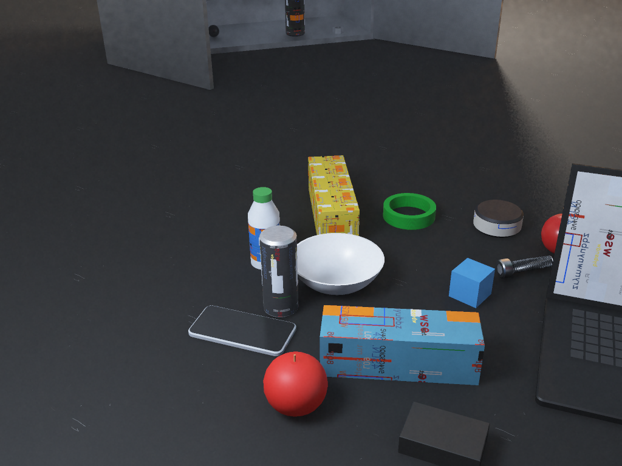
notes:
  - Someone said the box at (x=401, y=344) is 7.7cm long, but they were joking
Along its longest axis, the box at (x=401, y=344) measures 20.7cm.
